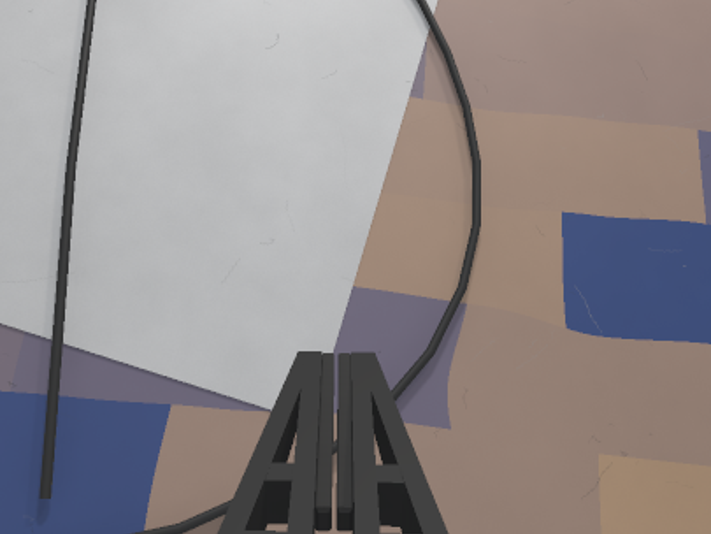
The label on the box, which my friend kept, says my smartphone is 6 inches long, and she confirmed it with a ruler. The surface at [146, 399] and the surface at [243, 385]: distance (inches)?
1.4 inches.
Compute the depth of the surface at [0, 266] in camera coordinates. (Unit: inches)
9.6 inches.
